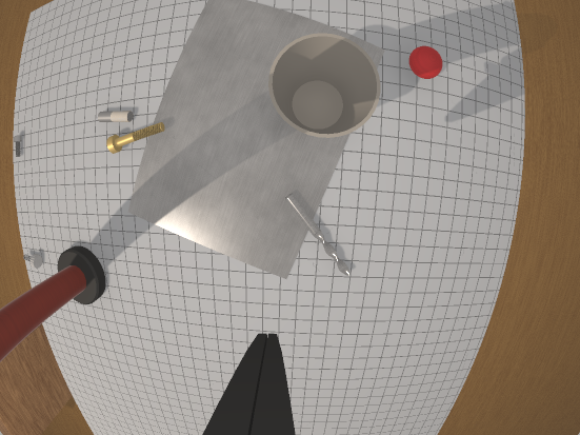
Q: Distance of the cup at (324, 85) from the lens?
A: Around 0.298 meters.
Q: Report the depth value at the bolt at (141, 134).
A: Around 0.302 meters.
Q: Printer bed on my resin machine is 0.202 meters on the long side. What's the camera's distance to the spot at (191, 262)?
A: Around 0.351 meters.
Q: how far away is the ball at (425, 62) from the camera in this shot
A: Around 0.258 meters.
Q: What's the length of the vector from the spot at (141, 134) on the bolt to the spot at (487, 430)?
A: Around 2.899 meters.
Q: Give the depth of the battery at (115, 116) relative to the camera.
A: Around 0.301 meters.
